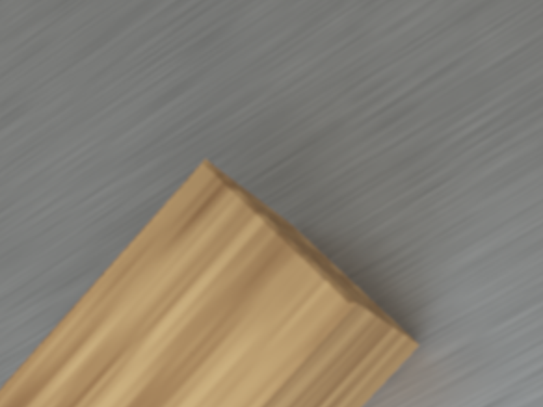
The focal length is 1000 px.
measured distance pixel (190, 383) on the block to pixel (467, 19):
14 centimetres.
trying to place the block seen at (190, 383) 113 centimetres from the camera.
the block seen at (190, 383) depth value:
23 centimetres.
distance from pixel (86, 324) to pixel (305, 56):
12 centimetres.
